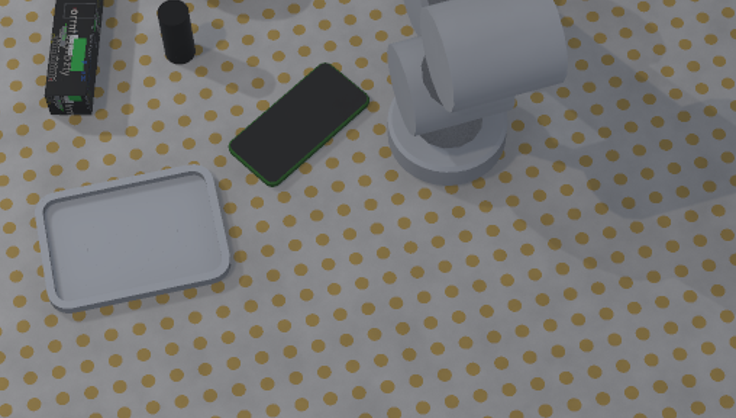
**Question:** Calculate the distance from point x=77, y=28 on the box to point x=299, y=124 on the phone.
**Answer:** approx. 0.25 metres

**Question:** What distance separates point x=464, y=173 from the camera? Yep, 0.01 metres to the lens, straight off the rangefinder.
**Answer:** 0.01 metres can't be right. It looks like about 1.7 metres.

